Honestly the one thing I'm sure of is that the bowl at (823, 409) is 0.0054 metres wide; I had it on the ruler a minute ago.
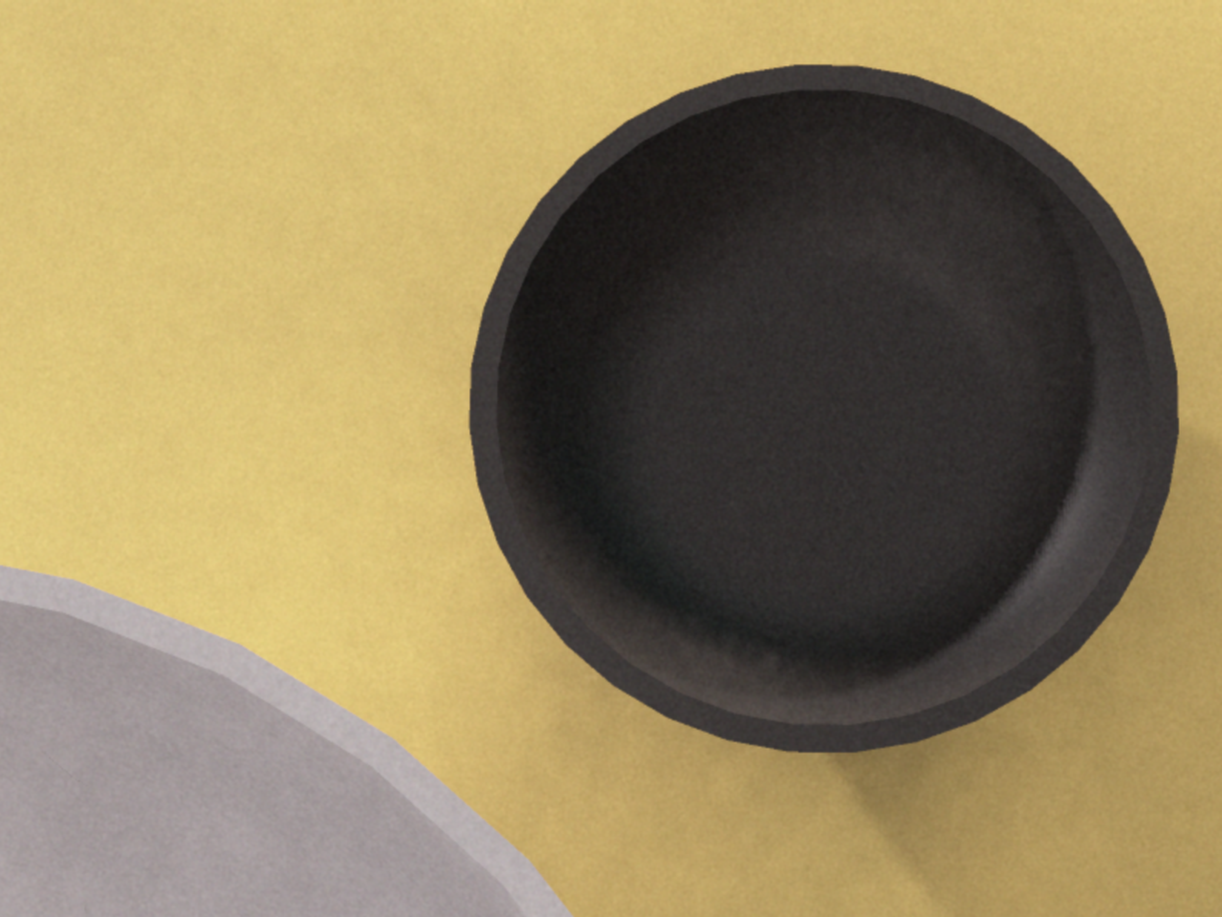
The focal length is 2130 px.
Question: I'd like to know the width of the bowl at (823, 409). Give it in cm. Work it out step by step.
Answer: 0.0054 metres can't be right, so I'll go by the picture.
Distance from the camera: about 23.2 cm
Edge pixels: (470, 408), (1178, 408)
Apparent span = 1178 - 470 = 708 px
True span = distance from the camera * apparent span / focal length = 23.2 * 708 / 2130 = 7.7 cm
